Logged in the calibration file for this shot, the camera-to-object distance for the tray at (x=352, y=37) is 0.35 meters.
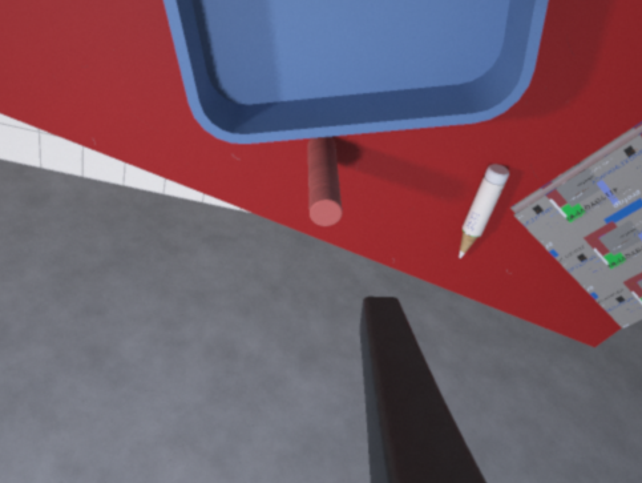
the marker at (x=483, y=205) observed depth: 0.422 meters
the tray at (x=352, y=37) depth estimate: 0.35 meters
